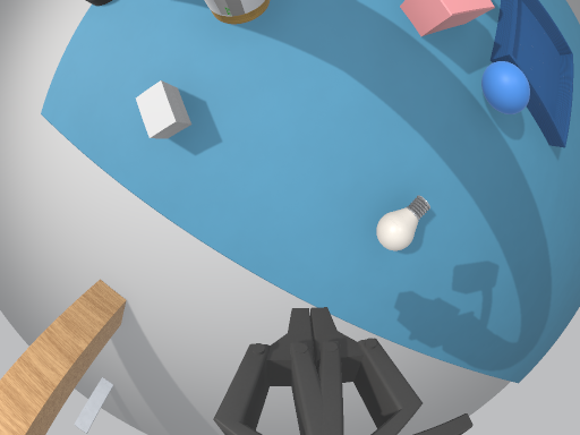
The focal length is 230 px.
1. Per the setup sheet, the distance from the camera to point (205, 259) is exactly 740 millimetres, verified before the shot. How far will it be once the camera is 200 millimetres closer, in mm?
540 millimetres.
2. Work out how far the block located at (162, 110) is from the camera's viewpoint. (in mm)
118 millimetres.
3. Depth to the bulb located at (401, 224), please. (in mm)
142 millimetres.
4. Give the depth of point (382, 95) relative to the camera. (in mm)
140 millimetres.
